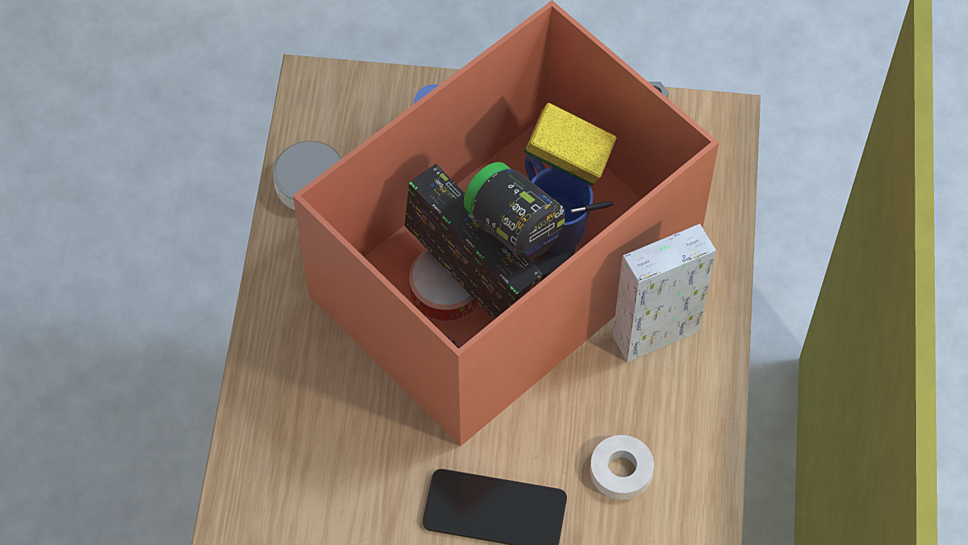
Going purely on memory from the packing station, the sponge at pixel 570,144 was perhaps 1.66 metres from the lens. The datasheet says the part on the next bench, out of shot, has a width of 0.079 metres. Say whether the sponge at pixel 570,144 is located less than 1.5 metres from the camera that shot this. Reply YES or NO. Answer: NO
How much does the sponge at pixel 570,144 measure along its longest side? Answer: Maybe 0.09 metres.
